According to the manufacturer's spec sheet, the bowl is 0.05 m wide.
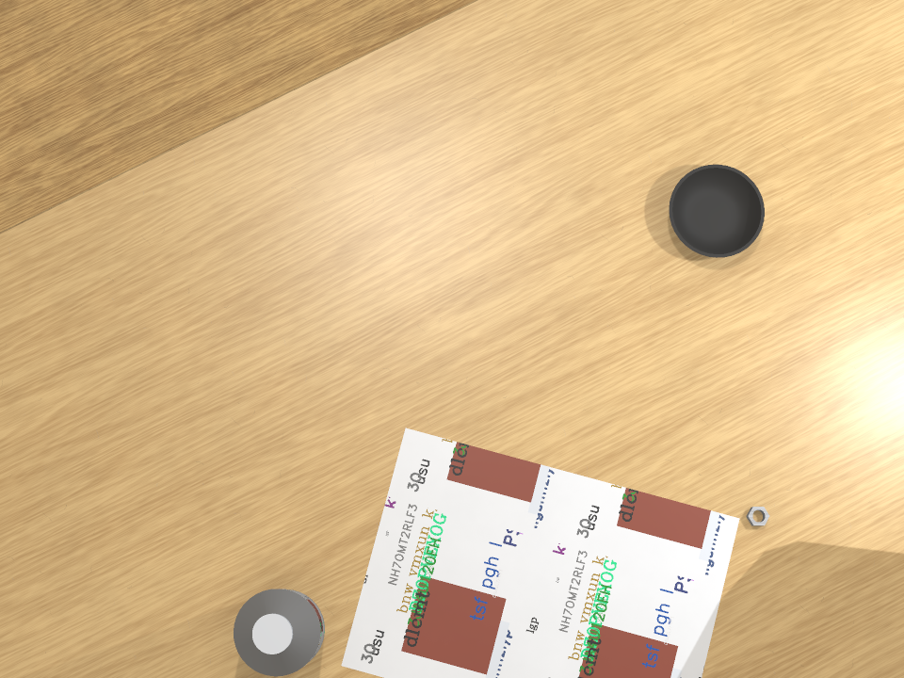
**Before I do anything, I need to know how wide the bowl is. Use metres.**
0.05 m

